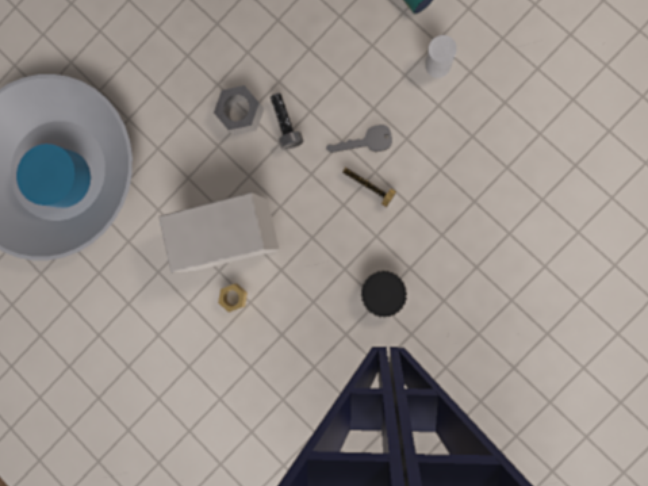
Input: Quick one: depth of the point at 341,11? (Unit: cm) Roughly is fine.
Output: 42
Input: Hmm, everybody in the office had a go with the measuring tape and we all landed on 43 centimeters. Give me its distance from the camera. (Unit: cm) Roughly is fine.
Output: 43
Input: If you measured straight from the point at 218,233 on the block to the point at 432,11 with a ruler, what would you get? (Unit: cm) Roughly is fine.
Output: 25
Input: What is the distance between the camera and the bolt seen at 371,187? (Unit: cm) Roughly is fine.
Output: 42
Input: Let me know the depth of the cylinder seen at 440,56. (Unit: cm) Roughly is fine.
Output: 39
